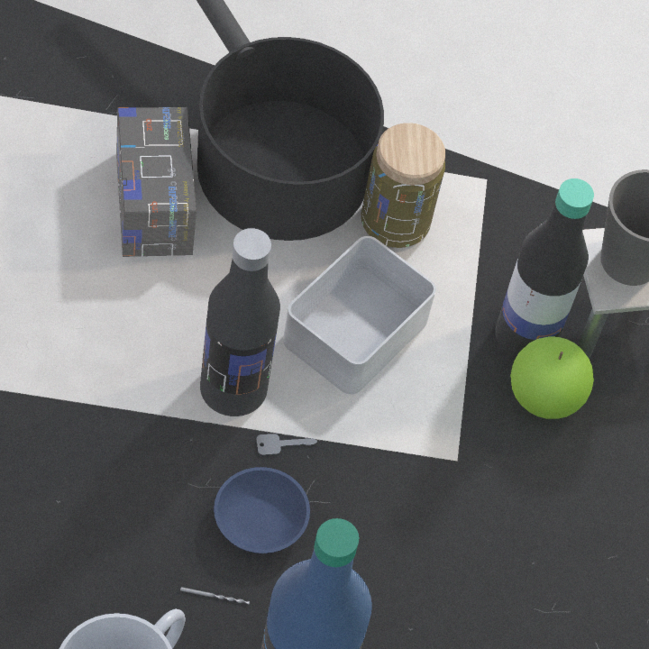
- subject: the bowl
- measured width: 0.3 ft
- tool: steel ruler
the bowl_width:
0.3 ft
